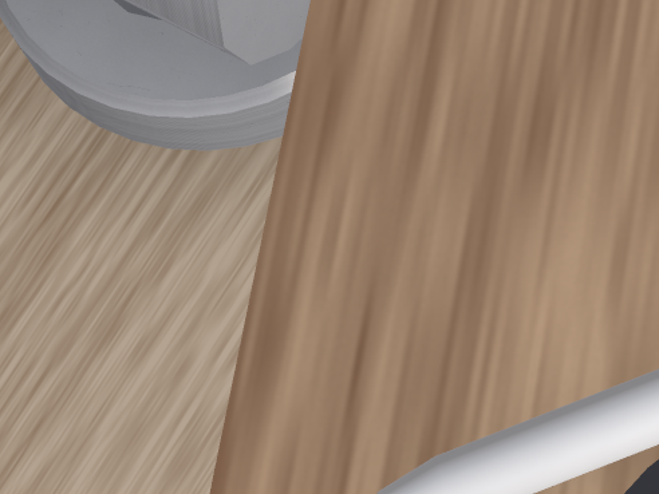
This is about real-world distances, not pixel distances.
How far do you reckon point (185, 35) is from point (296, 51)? ~0.036 m
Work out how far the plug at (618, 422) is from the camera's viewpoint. ~0.266 m
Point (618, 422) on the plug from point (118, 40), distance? ~0.55 m
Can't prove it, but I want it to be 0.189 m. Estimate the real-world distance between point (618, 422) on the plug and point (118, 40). ~0.55 m
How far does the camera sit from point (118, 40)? ~0.801 m
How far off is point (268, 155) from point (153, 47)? ~0.052 m
